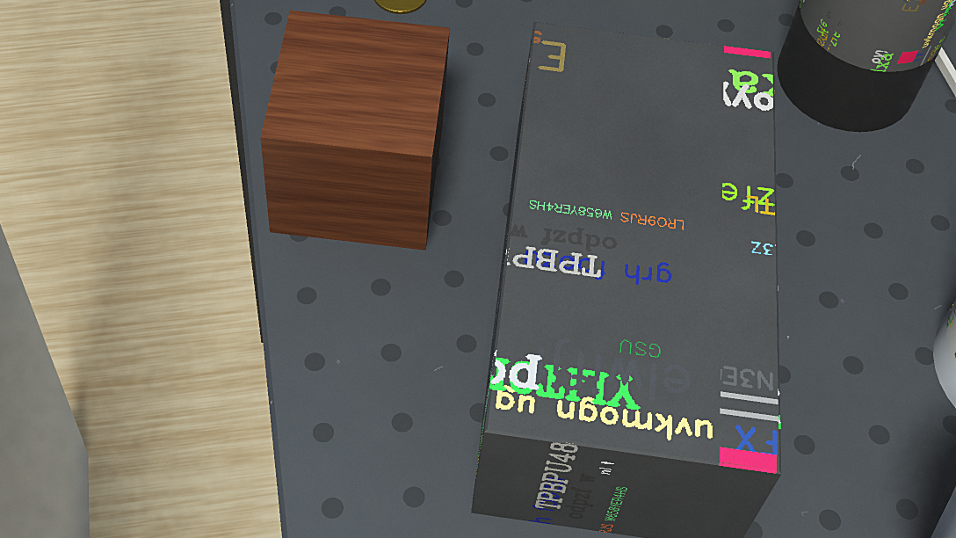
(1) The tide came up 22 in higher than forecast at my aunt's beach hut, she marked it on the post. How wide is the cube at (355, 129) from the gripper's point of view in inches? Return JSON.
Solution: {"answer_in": 2.5}
